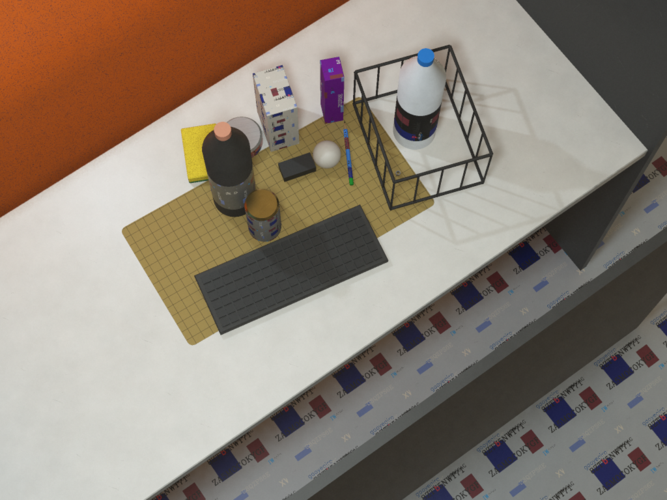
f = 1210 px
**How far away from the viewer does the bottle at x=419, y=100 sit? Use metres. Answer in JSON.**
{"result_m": 2.26}

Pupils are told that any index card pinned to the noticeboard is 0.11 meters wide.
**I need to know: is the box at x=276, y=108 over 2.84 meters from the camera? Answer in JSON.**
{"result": false}

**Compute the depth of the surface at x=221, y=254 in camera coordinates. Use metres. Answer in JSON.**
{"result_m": 2.39}

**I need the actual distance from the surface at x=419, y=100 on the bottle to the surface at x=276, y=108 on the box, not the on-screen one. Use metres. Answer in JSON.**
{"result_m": 0.27}

